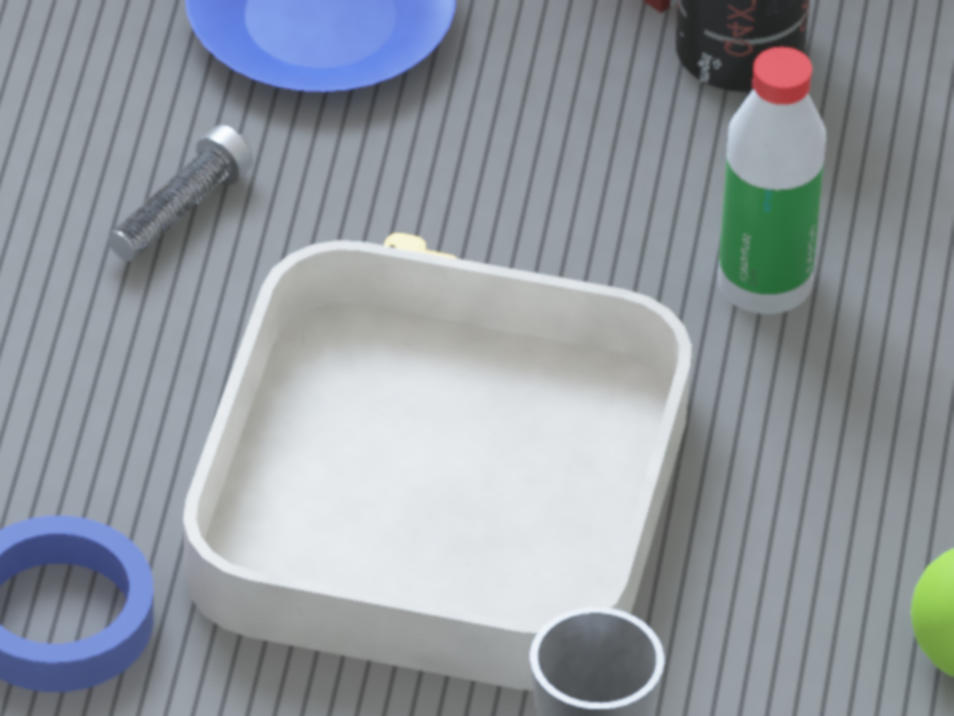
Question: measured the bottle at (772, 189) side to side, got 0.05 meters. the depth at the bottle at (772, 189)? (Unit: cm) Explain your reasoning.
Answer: Actual span = 5.0 cm (as stated)
Endpoints: (725, 176), (820, 184)
Span in pixels = sqrt((820 - 725)^2 + (184 - 176)^2) = 95 px
Focal length ≈ 6150 px
Distance from the camera = focal length * actual span / span in pixels = 6150 * 5.0 / 95 = 323.7 cm
